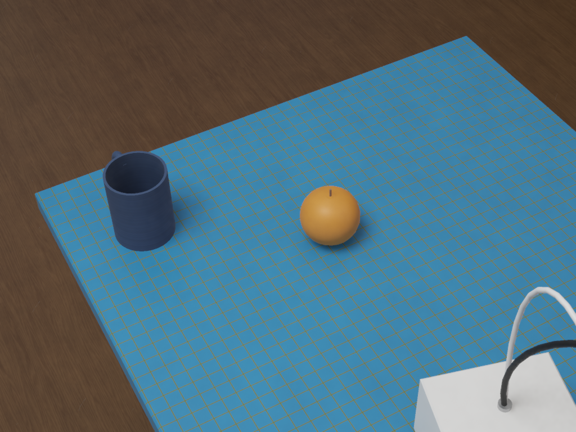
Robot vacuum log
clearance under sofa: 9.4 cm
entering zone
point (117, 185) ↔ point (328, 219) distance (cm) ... 24.8
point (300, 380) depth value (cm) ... 102.3
